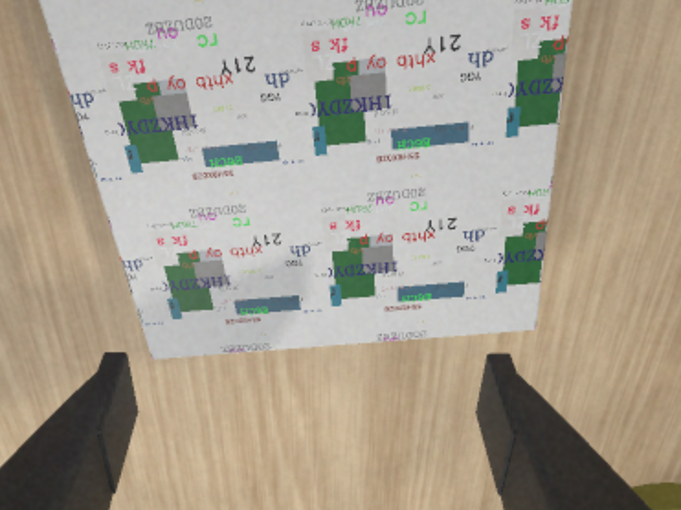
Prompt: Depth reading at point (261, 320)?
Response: 26 centimetres or so.

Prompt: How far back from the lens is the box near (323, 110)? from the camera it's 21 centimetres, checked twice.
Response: No need to estimate: it's 21 centimetres.

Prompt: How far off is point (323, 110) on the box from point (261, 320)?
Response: 8 centimetres

